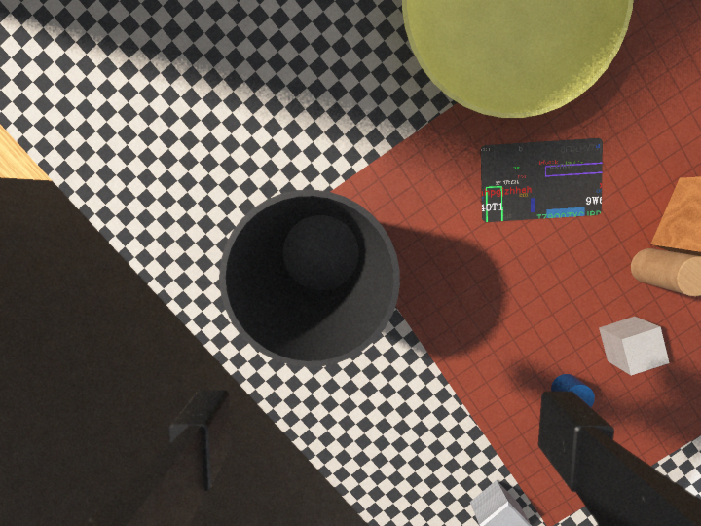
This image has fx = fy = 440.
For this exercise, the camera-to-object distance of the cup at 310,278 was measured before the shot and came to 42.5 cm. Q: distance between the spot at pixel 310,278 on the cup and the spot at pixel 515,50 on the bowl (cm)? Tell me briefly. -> Straight line: 27.8 cm.
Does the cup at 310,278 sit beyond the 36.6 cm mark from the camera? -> yes
